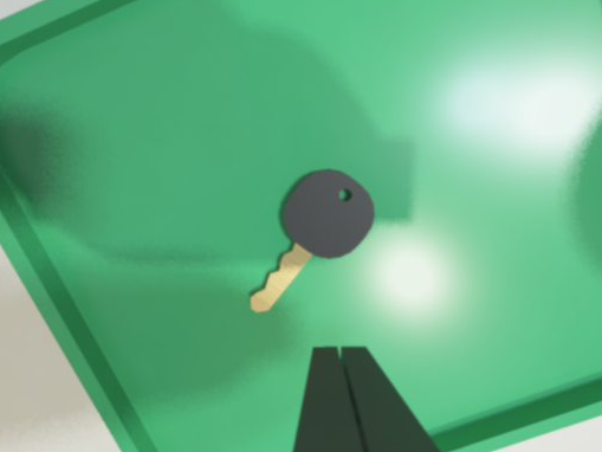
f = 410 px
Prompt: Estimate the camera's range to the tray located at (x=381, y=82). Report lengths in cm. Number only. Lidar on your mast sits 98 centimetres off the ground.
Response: 13

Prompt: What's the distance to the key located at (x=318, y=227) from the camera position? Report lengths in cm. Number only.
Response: 13

